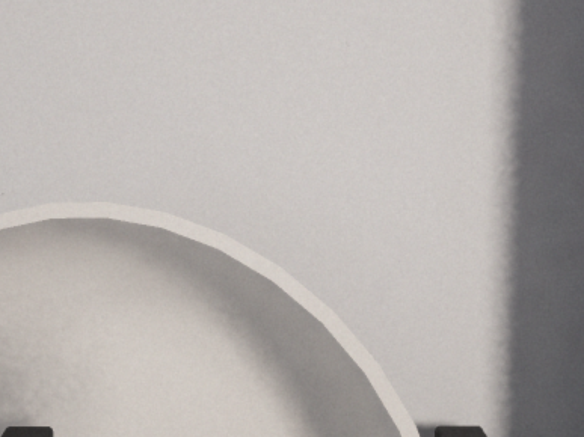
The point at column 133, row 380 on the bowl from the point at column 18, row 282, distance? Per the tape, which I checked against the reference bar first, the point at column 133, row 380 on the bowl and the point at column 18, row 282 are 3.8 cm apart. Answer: 3.8 cm.
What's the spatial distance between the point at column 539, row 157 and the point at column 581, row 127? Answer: 1 cm.
